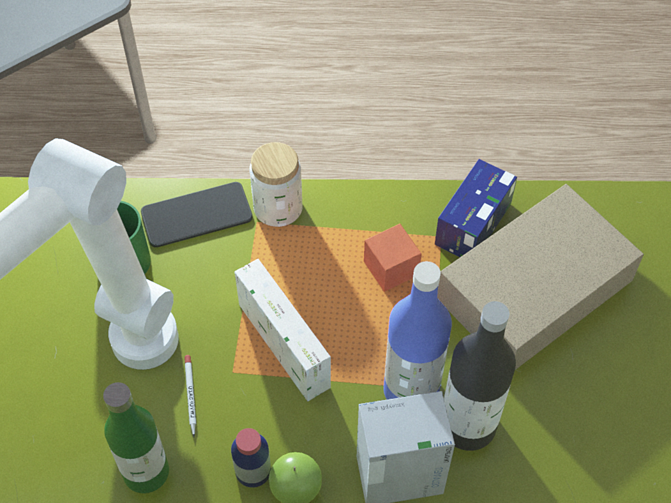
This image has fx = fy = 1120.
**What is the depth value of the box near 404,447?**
Around 130 centimeters

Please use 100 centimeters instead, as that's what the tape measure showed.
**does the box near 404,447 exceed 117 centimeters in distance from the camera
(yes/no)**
No

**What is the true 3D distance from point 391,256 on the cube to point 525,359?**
Around 18 centimeters

